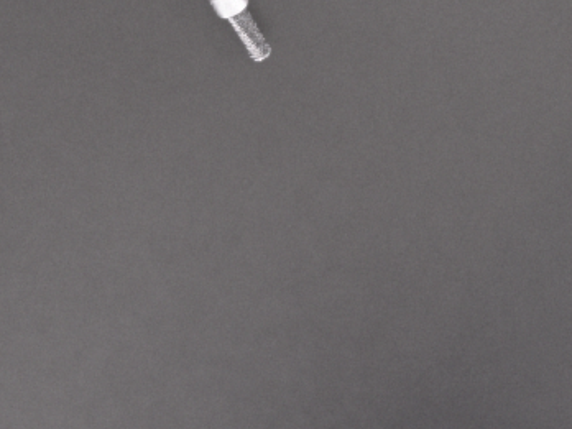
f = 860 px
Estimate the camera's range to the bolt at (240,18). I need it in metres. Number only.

0.38

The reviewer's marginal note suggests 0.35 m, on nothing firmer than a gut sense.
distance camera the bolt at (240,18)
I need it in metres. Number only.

0.38

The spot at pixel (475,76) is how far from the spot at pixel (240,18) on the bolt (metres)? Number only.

0.13

